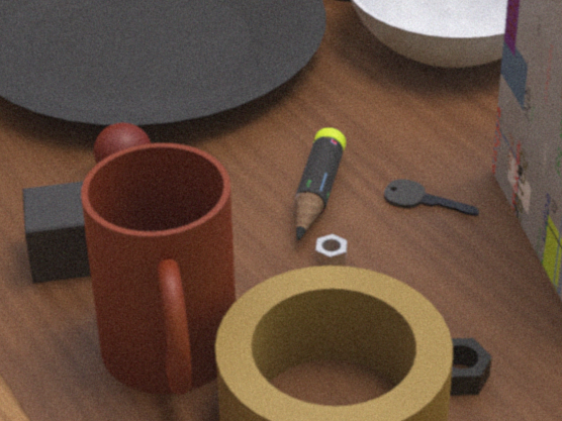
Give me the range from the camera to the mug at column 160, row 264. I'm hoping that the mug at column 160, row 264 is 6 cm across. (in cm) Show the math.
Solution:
Real size ≈ 6.8 cm
Opposite edges: (91, 272), (234, 265)
Apparent size = sqrt((234 - 91)^2 + (272 - 265)^2) = 143 px
Focal length ≈ 1400 px
Depth = focal length * real size / apparent size = 1400 * 6.8 / 143 = 66.6 cm
